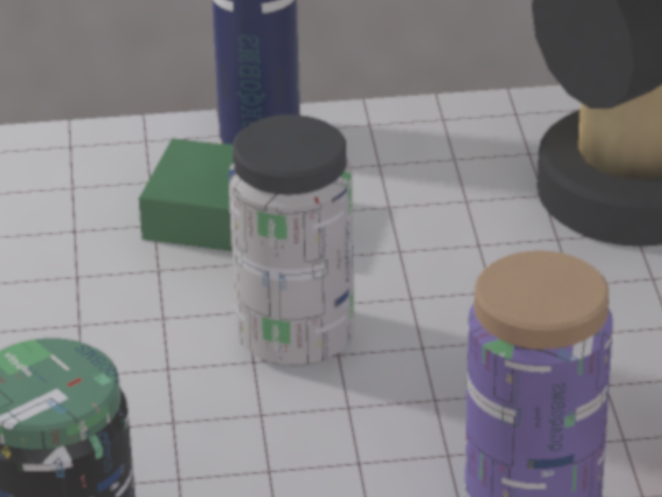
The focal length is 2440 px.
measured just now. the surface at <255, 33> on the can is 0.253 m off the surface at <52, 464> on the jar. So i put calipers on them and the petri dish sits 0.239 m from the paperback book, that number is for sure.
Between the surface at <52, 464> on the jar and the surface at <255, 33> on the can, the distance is 0.253 m.
